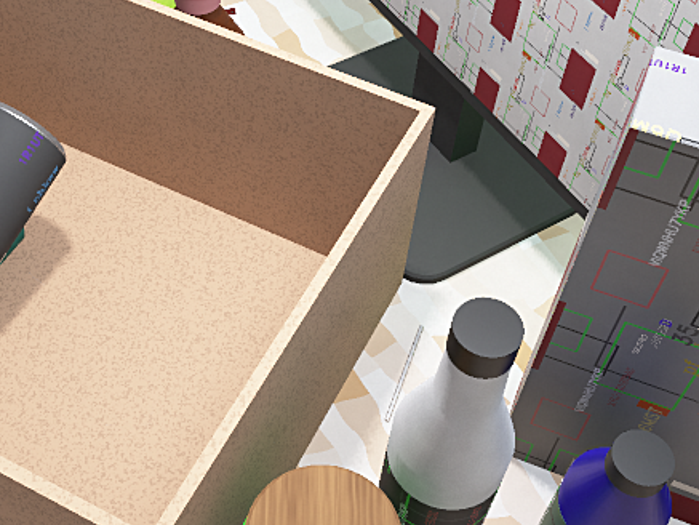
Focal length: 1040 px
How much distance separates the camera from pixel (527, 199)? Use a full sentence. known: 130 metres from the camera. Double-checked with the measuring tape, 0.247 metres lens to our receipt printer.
Roughly 0.774 metres. The 130 metres figure must have the wrong number or unit.
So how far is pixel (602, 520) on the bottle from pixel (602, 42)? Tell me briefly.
About 0.256 metres.
